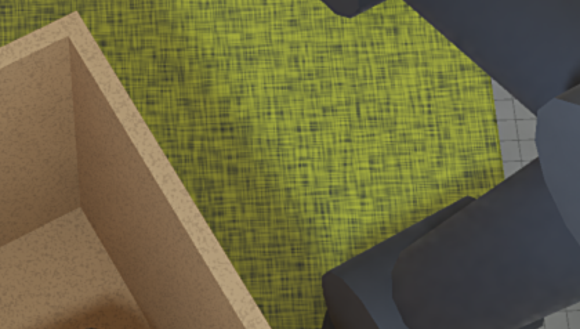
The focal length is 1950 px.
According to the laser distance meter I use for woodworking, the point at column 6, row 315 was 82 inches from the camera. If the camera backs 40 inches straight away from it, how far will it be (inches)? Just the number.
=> 122
